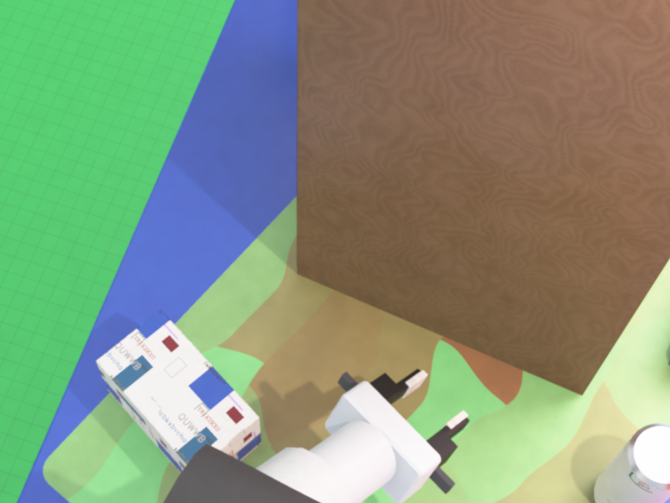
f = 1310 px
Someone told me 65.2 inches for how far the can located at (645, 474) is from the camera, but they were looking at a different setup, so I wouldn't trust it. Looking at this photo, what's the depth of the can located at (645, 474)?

39.5 inches

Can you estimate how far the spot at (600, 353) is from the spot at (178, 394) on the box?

13.8 inches

